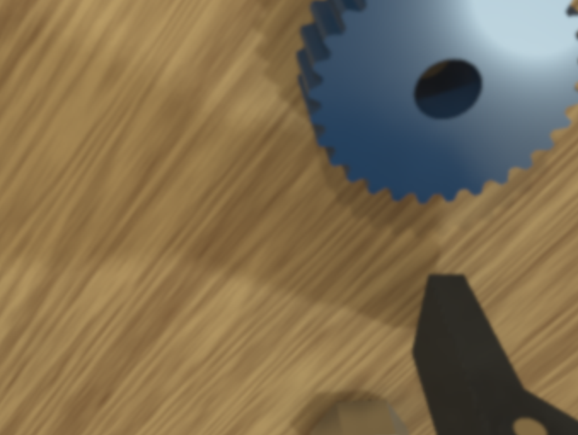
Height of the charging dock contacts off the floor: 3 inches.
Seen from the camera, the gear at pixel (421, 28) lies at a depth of 4 inches.
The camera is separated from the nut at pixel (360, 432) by 7 inches.
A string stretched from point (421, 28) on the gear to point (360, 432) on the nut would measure 4 inches.
